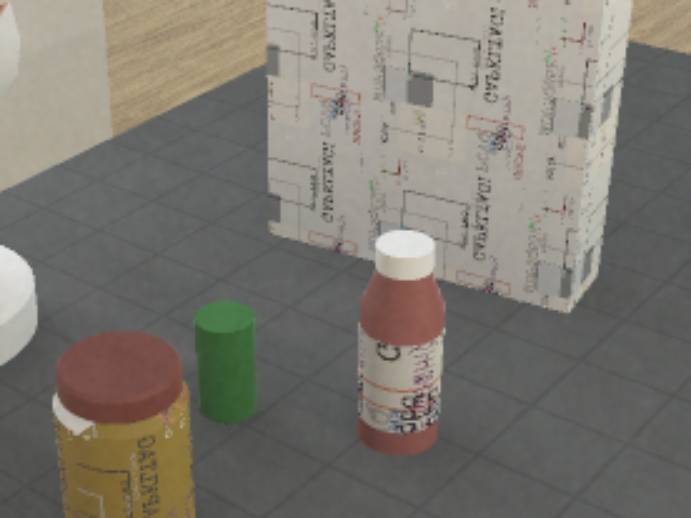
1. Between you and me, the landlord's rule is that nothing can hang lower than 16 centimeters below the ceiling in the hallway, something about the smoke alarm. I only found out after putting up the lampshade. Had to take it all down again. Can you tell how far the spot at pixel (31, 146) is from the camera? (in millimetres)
2079 mm
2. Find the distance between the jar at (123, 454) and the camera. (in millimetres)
618 mm
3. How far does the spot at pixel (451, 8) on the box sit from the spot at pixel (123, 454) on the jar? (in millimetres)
359 mm
